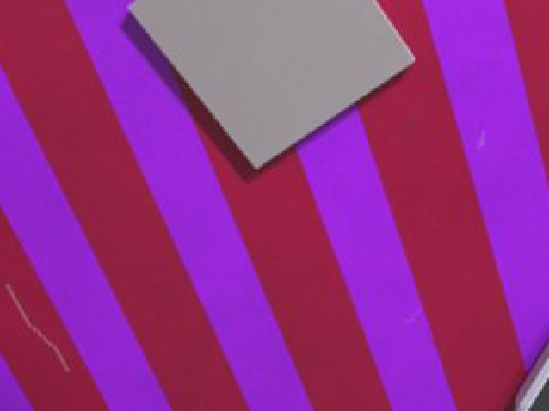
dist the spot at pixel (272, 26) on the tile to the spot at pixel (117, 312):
8.9 cm
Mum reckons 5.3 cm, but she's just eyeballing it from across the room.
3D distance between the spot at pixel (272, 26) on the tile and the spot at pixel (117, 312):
8.9 cm
